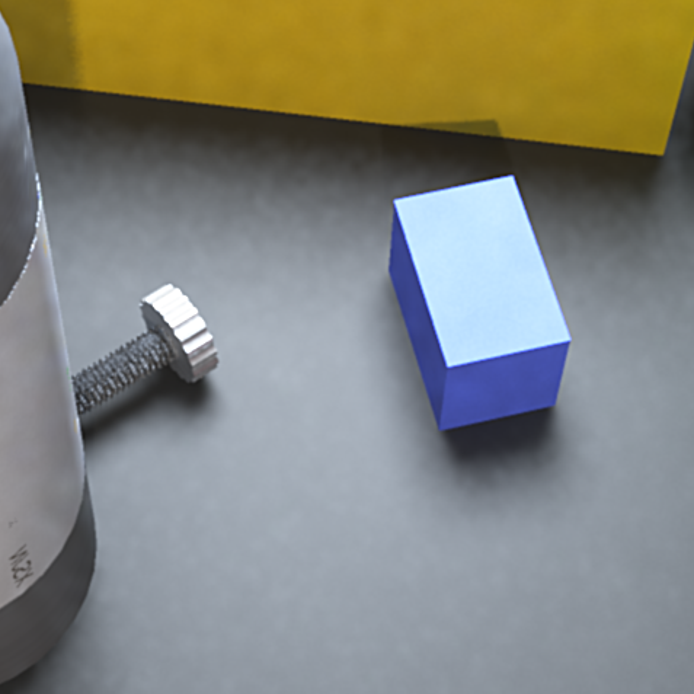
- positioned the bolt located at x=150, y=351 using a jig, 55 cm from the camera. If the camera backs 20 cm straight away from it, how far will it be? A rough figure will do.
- 75 cm
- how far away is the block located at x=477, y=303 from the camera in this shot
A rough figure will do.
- 54 cm
